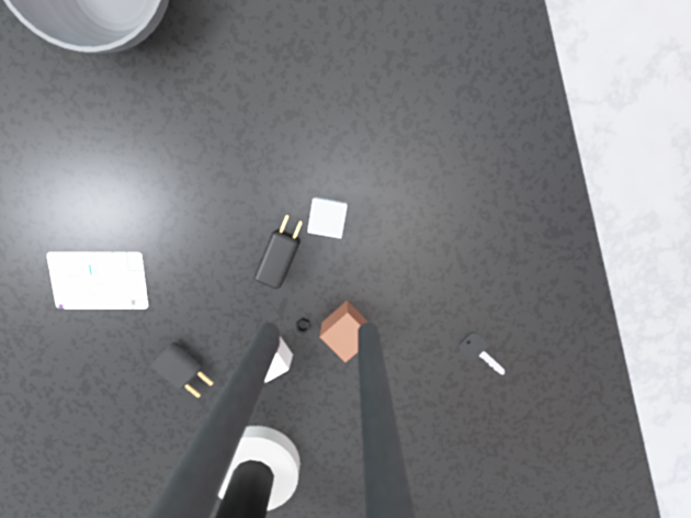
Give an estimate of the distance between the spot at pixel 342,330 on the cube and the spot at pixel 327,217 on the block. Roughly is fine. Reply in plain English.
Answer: I'd say 10 cm.
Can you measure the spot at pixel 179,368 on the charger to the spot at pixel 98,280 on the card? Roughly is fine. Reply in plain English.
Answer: 11 cm
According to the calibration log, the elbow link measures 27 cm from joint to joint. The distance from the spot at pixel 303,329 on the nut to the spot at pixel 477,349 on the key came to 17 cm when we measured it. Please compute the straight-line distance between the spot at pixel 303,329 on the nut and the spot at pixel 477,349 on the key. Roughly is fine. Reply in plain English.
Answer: Straight line: 17 cm.
